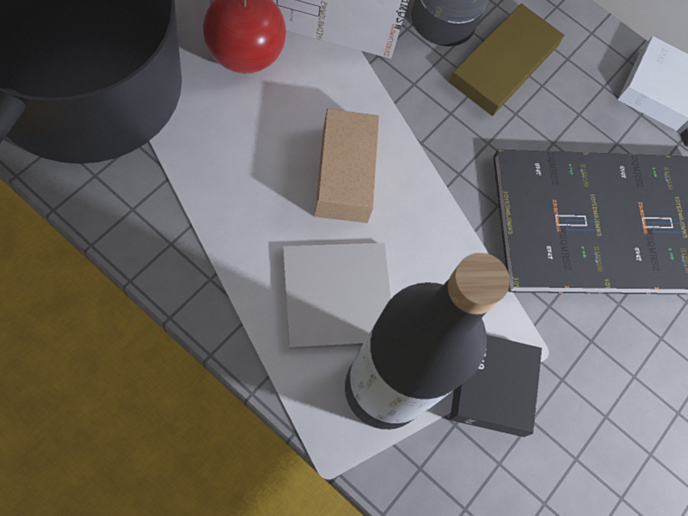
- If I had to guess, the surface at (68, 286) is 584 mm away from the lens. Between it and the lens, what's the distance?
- 1475 mm.
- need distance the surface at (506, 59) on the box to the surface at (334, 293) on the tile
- 331 mm.
